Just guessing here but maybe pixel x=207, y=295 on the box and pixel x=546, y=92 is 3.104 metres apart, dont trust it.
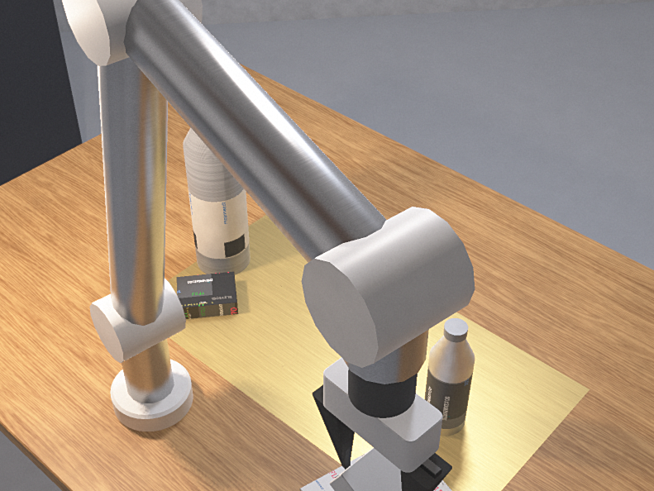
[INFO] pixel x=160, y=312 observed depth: 1.174 metres
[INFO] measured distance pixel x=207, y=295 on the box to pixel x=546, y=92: 2.254 metres
